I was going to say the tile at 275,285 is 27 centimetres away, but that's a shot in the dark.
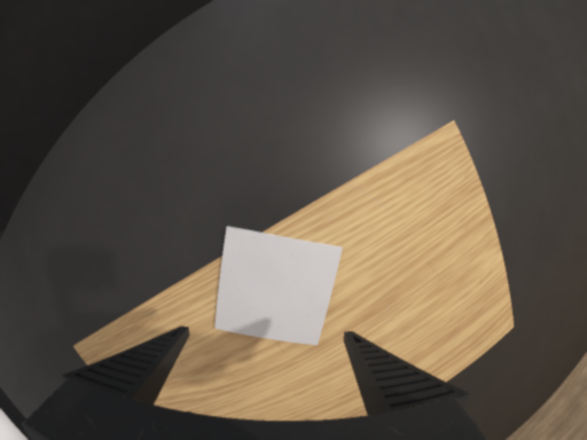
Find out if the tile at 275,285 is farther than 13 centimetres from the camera yes
